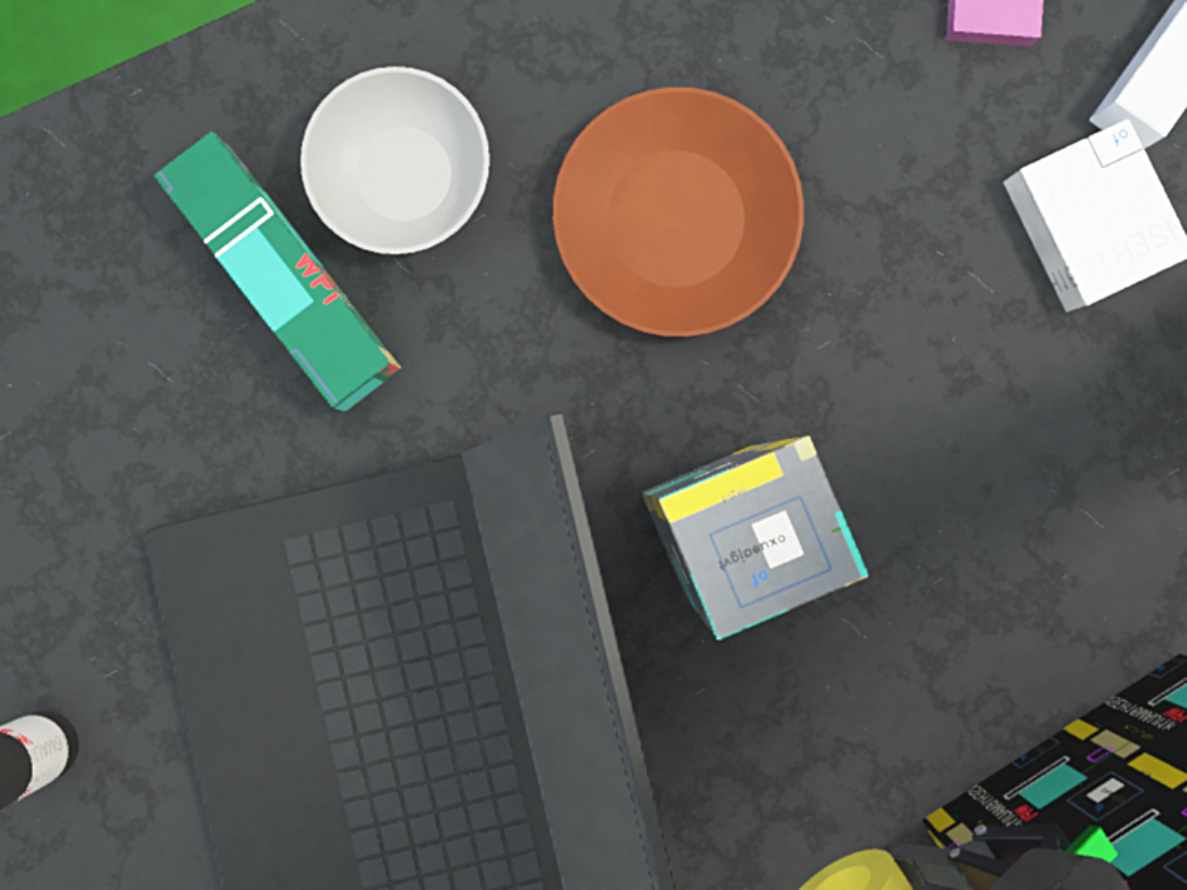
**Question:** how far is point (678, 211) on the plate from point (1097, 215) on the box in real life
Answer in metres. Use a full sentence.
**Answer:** The 3D distance between point (1097, 215) on the box and point (678, 211) on the plate comes to 0.261 metres.

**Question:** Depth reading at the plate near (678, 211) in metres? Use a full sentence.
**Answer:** The plate near (678, 211) has a depth from the camera of 0.711 metres.

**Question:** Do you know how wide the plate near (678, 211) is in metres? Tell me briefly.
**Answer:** Edge to edge, the plate near (678, 211) spans 0.158 metres.

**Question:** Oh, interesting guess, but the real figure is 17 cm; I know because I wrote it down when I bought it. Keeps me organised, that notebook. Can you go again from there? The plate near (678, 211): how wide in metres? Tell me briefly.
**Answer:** The plate near (678, 211) has a width of 0.17 metres.

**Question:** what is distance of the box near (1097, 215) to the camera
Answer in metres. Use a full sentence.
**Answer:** The distance between the lens and the box near (1097, 215) is 0.737 metres.

